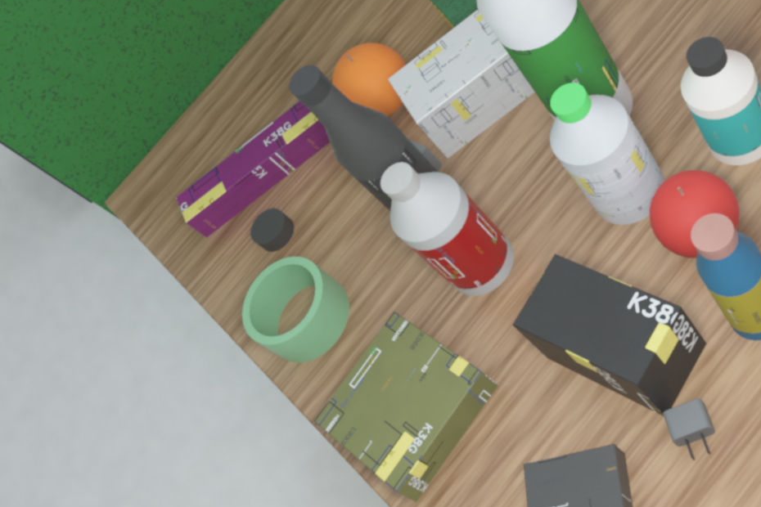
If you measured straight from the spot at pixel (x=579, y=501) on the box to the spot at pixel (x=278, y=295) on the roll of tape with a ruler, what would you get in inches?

15.8 inches

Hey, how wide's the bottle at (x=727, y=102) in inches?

2.3 inches

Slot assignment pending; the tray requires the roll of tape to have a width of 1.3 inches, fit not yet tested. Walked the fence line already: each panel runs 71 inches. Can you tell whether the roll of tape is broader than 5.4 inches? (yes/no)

no

